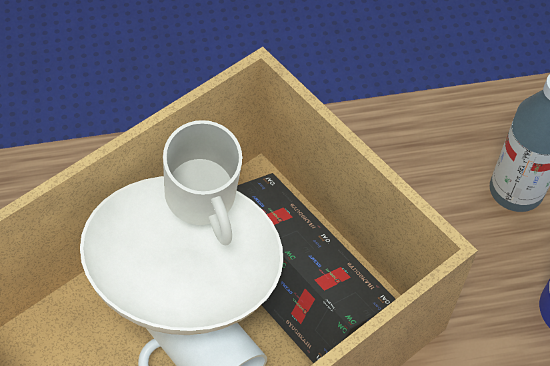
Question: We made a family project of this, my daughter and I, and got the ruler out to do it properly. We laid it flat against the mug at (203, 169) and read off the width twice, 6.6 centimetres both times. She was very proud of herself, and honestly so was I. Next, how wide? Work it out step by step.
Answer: True size: about 6.6 cm, as given
No estimate is needed, so the answer is 6.6 cm.
